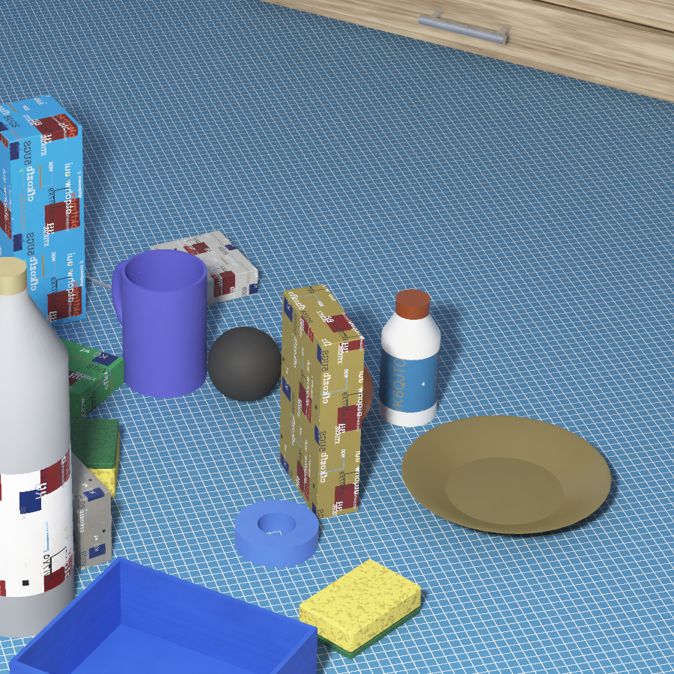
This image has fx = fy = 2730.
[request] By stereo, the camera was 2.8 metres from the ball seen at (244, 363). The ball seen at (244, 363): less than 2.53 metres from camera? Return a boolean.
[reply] false
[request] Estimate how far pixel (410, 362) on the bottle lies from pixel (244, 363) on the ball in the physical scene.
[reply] 0.17 metres
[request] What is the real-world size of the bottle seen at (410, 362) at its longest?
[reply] 0.15 metres
